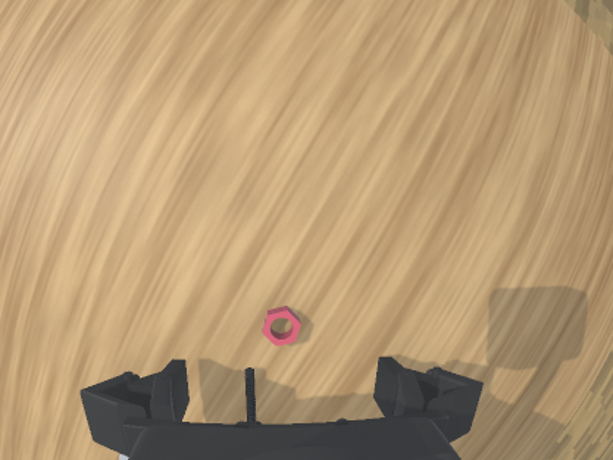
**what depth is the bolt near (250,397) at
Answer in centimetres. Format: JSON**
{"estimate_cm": 15.3}

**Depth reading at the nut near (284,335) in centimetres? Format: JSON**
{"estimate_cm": 15.7}

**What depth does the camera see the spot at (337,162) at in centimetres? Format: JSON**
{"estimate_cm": 15.9}

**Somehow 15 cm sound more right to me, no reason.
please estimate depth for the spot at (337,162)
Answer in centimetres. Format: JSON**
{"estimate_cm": 15.9}

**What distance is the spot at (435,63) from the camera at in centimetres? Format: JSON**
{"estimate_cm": 16.2}

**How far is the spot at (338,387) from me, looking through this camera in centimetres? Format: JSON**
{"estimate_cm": 16.5}

